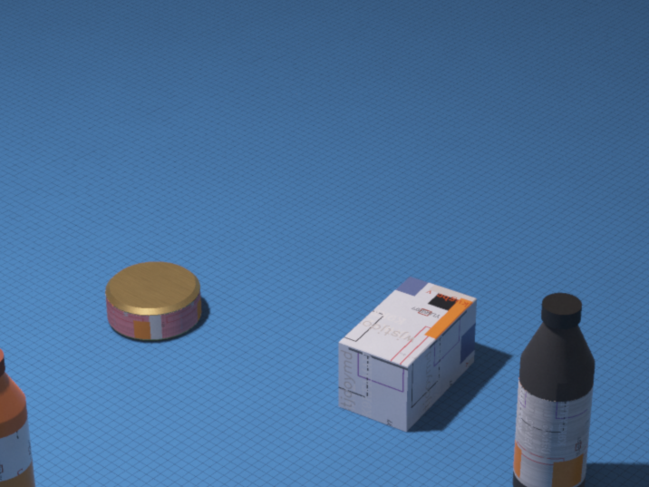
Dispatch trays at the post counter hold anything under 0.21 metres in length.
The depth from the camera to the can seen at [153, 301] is 1.68 metres.
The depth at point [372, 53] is 2.17 metres.
